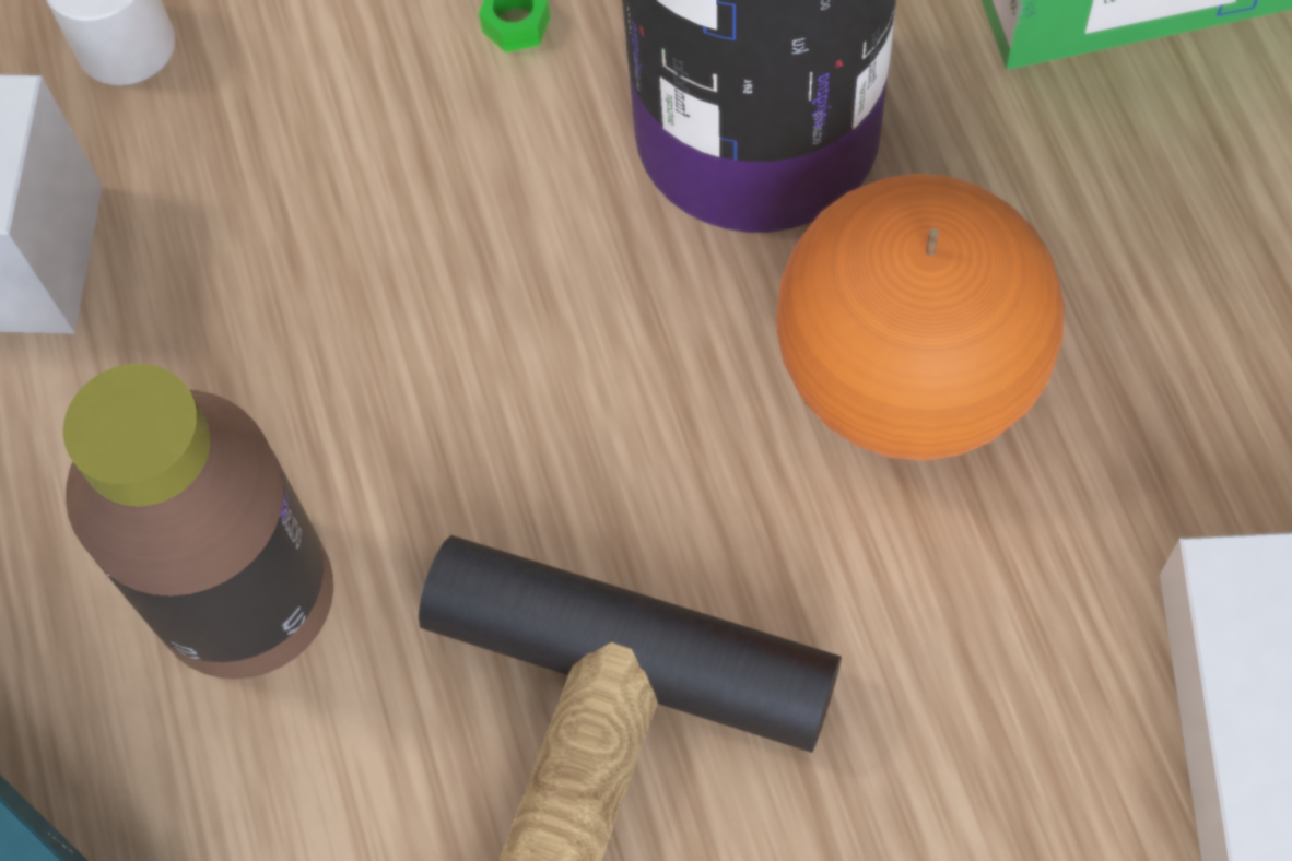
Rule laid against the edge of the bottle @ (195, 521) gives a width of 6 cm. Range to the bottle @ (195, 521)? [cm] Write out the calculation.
Real size ≈ 6.0 cm, as given
Opposite edges: (112, 583), (273, 454)
Size in the image = √((273 - 112)² + (583 - 454)²) = 206 px
Focal length ≈ 2010 px
Distance = focal length · real size / size in the image = 2010 · 6.0 / 206 = 58.5 cm
